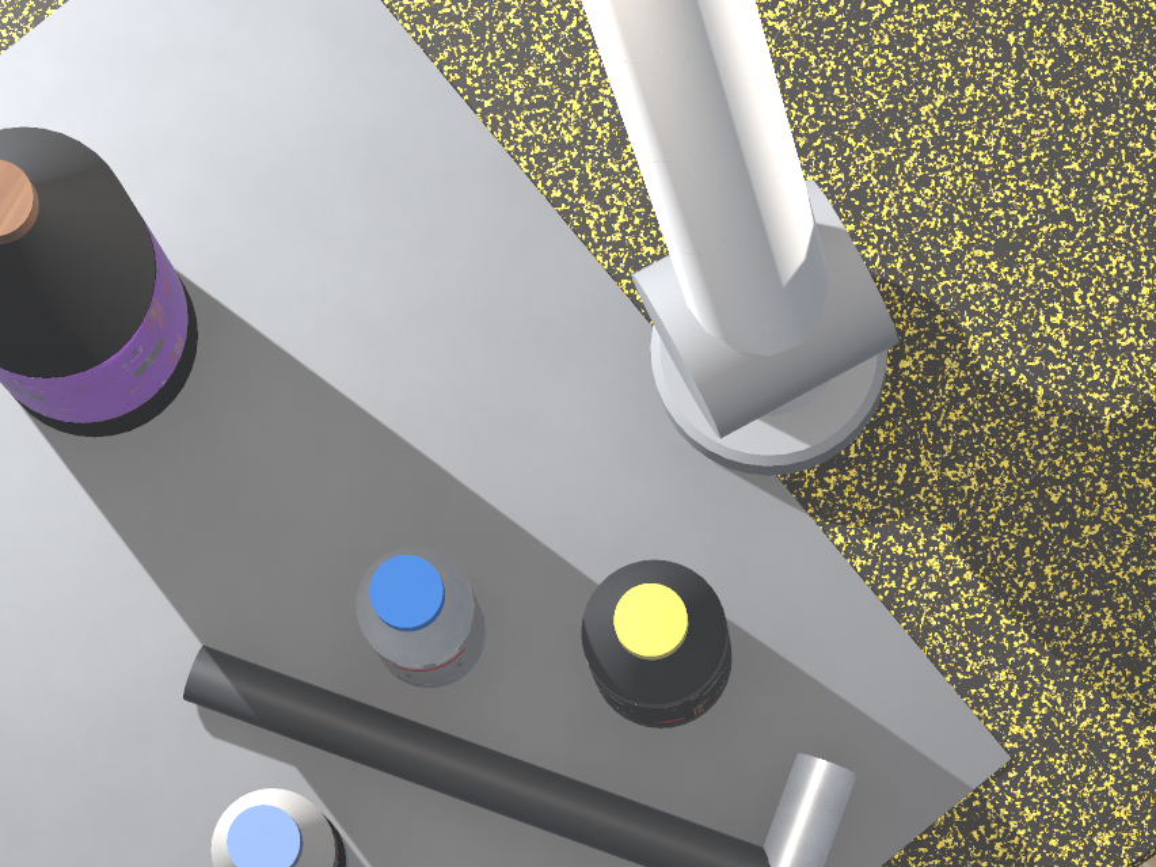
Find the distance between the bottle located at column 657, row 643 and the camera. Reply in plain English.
2.48 m, roughly.

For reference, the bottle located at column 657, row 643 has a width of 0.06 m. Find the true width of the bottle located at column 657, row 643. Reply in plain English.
0.06 m

